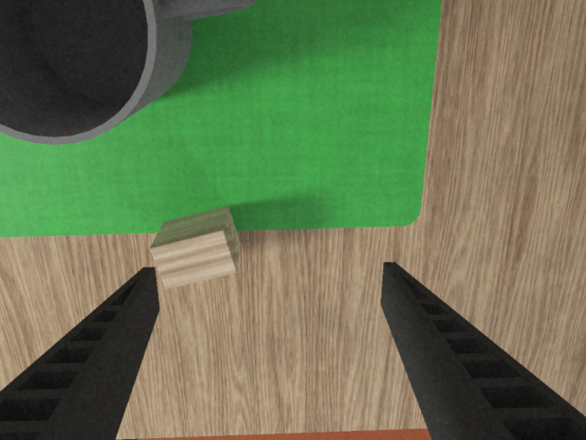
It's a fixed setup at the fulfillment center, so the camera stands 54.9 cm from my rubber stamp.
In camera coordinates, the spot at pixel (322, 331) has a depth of 33.3 cm.
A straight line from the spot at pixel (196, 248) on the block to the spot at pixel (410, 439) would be 163.8 cm long.
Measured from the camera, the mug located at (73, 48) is 25.2 cm away.
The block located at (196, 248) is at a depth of 26.1 cm.
